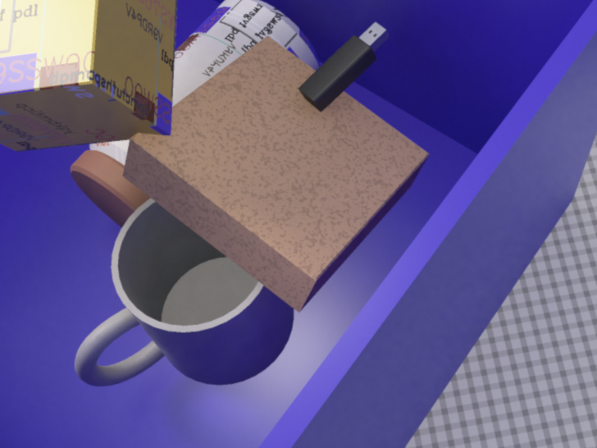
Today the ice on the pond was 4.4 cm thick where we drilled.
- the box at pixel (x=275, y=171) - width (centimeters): 10.5
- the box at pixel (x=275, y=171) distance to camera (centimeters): 41.1
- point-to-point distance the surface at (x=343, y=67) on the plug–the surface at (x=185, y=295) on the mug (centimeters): 16.3
